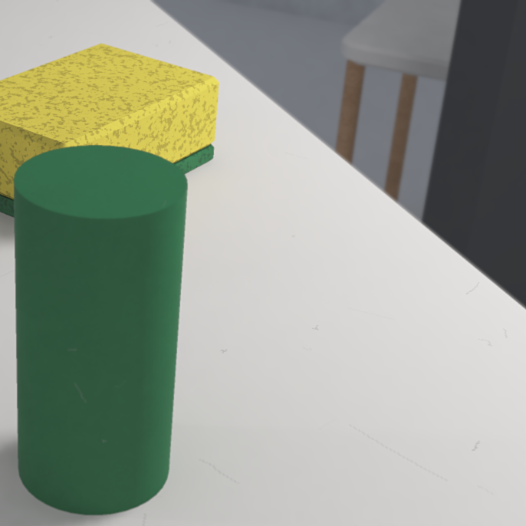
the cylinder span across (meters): 0.034
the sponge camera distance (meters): 0.388
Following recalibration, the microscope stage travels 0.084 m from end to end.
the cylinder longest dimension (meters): 0.082
